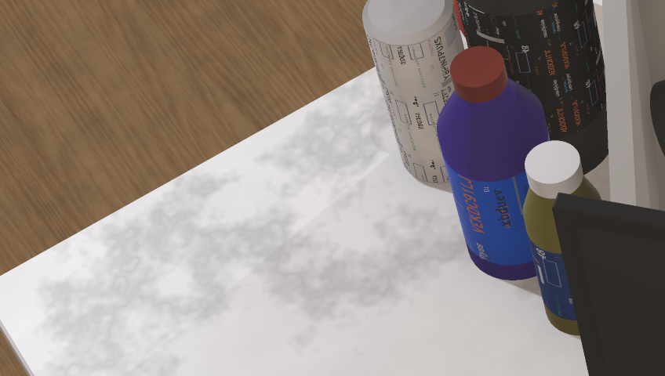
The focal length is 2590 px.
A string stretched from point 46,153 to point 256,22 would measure 26.6 cm.
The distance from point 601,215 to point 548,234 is 42.9 cm.
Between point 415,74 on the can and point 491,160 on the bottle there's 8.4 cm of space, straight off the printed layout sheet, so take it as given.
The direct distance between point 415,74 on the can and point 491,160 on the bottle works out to 8.4 cm.
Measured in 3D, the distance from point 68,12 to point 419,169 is 129.1 cm.
